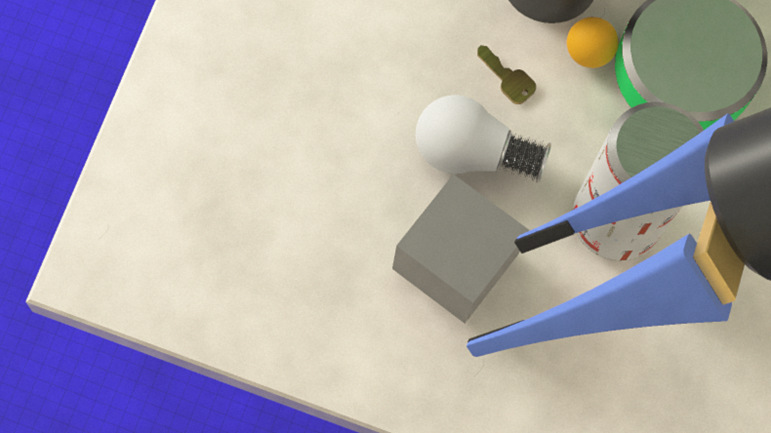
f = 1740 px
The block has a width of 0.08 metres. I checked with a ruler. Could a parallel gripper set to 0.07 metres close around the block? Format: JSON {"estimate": false}
